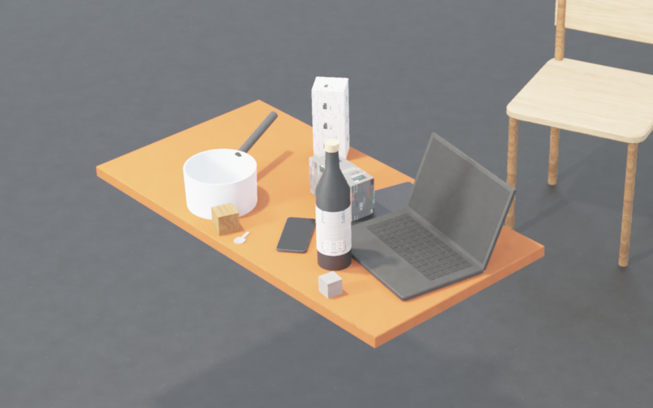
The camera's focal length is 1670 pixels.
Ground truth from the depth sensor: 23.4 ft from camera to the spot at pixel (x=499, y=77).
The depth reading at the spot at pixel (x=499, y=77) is 23.4 ft.
